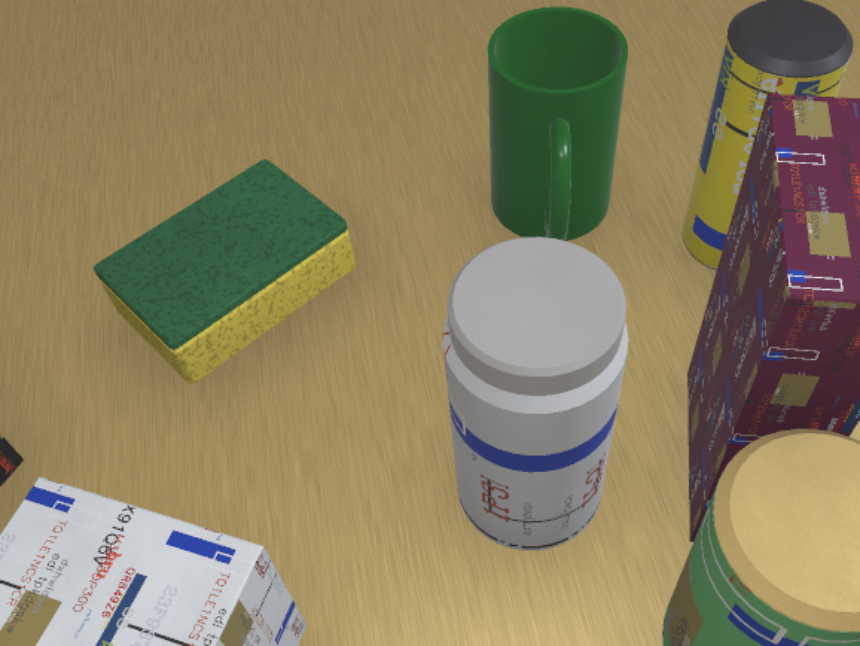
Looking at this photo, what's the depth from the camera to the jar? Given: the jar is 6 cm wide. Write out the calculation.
True span ≈ 6.0 cm (your figure)
Edge pixels: (448, 393), (619, 393)
Span in pixels = 619 - 448 = 171 px
Focal length ≈ 900 px
Distance = focal length * true span / span in pixels = 900 * 6.0 / 171 = 31.6 cm
